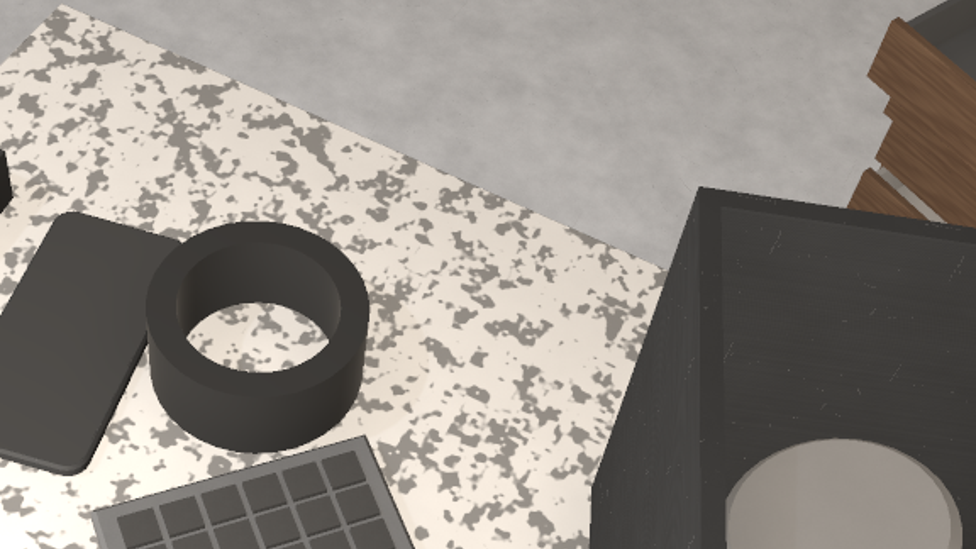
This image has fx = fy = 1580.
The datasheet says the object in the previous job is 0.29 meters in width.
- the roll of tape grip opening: 0.1 meters
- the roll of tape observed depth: 0.78 meters
